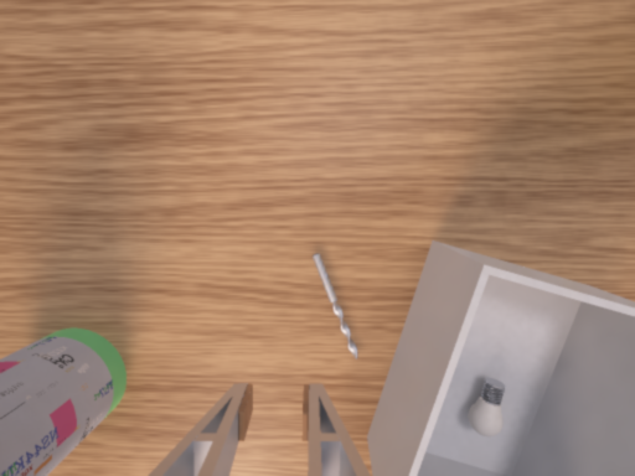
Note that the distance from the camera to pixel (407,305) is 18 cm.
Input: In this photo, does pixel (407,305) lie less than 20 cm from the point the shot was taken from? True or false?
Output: true
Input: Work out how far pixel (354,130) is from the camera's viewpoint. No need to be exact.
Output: 17 cm
